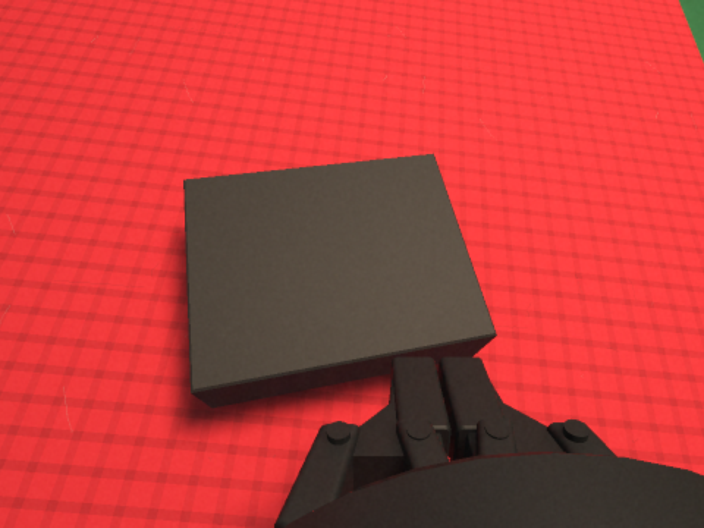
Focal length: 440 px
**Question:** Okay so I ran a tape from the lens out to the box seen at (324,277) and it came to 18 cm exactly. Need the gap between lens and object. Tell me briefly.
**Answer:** Relative to the camera, the box seen at (324,277) sits at a depth of 18 cm.

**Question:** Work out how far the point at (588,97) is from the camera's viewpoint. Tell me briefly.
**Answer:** In camera coordinates, the point at (588,97) has a depth of 29.1 cm.

